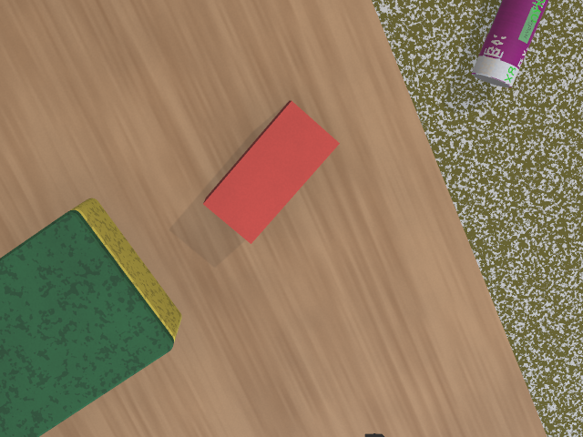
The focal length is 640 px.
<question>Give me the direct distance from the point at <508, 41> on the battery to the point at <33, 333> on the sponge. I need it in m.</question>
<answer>around 0.235 metres</answer>
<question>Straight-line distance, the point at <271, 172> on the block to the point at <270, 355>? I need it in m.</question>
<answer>around 0.094 metres</answer>
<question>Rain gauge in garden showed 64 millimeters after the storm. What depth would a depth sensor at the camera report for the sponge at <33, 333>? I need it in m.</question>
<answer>around 0.266 metres</answer>
